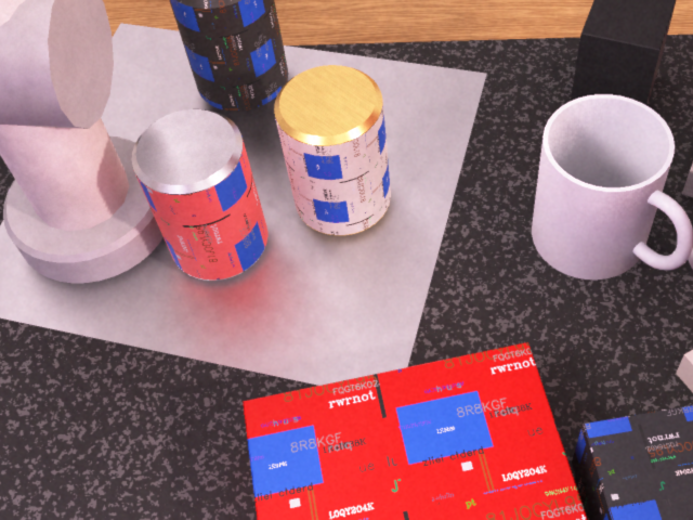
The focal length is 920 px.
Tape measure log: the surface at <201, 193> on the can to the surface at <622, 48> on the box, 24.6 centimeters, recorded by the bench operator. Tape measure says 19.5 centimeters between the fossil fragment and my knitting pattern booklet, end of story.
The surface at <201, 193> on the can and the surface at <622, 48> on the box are 24.6 centimeters apart.
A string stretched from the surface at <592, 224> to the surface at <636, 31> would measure 12.9 centimeters.
